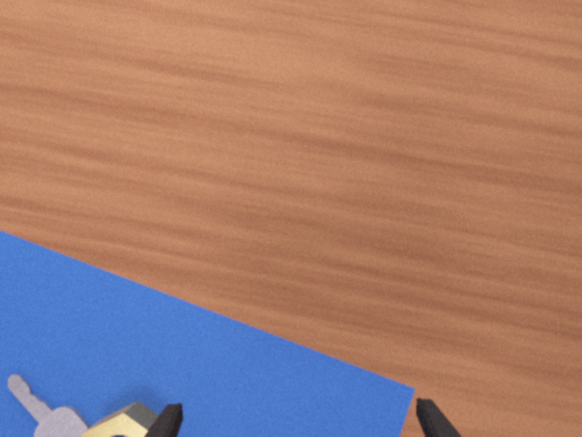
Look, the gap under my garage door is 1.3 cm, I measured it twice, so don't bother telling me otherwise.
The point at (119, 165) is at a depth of 20.9 cm.
